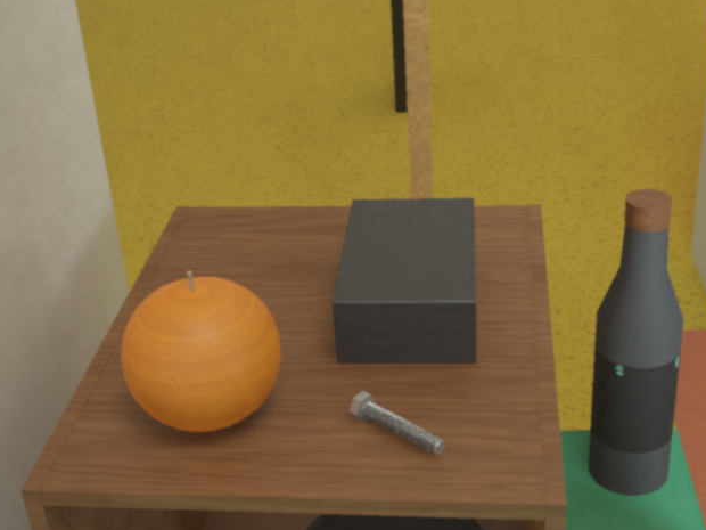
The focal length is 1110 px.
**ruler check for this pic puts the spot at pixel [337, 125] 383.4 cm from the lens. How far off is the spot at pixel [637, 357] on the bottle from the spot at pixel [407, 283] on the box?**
28.1 cm

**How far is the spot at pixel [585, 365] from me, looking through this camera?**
251.1 cm

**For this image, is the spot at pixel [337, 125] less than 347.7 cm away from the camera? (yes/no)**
no

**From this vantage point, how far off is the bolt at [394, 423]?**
59.3 cm

